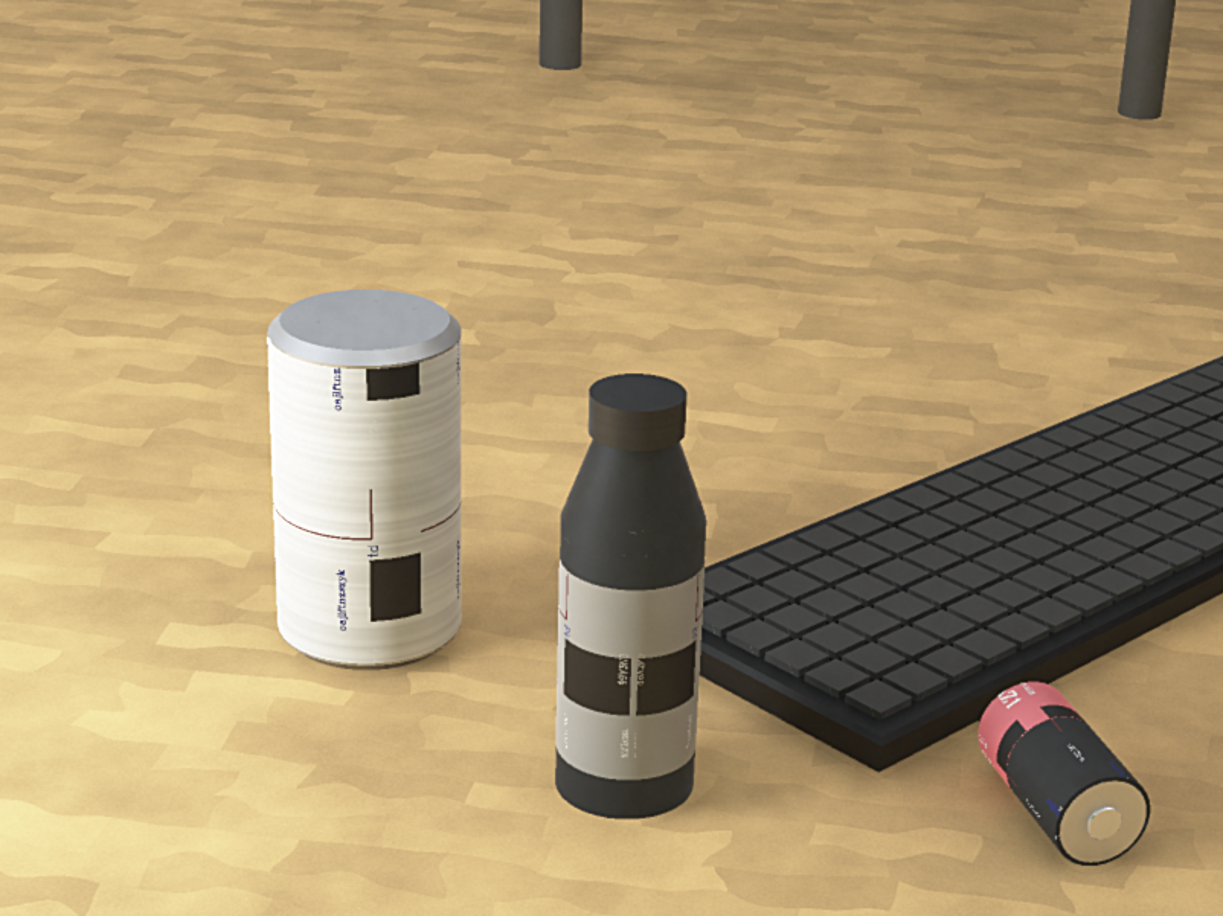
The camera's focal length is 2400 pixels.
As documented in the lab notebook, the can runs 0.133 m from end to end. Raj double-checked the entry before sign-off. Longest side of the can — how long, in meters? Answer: 0.133 m
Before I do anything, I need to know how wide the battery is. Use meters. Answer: 0.032 m
